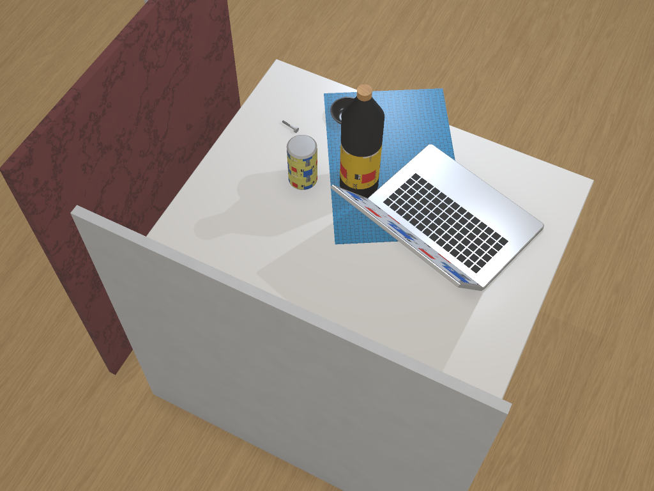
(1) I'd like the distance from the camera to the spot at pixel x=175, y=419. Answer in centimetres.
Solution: 225 cm
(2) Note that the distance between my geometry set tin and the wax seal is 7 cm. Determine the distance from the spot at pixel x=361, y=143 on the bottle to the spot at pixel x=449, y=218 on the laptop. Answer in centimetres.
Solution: 28 cm
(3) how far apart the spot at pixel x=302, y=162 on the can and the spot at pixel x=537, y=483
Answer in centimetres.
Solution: 105 cm
